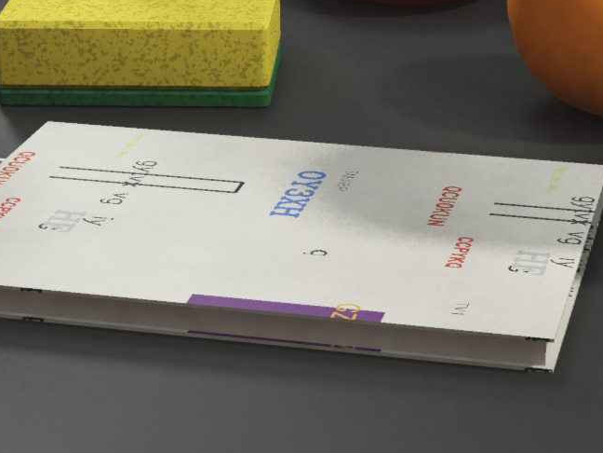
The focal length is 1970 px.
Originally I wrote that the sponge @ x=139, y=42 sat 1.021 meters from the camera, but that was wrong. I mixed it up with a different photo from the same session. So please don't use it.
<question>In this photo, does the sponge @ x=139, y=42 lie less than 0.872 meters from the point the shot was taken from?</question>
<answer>yes</answer>
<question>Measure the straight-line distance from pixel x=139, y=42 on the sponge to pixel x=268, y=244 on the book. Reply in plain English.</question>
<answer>A straight line from pixel x=139, y=42 on the sponge to pixel x=268, y=244 on the book would be 0.144 meters long.</answer>
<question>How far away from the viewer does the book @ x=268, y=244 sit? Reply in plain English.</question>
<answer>The camera sees the book @ x=268, y=244 at a depth of 0.523 meters.</answer>
